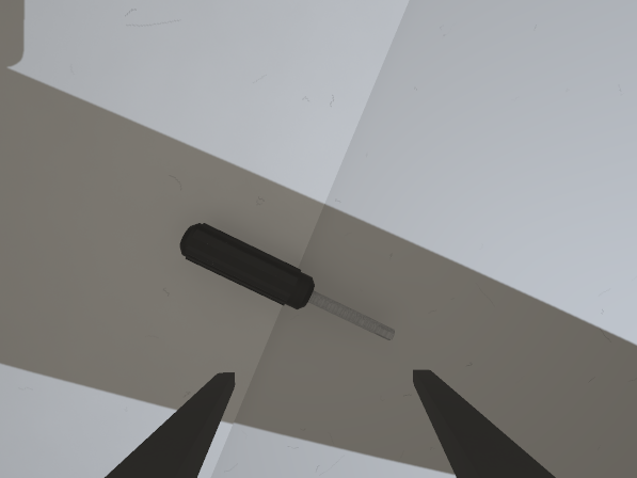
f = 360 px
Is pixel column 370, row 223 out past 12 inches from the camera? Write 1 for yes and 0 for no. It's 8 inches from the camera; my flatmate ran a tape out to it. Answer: 0
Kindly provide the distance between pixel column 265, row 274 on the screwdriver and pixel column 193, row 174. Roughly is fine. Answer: 3 inches
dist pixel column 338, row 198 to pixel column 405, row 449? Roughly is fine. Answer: 6 inches
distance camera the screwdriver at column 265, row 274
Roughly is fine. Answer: 7 inches
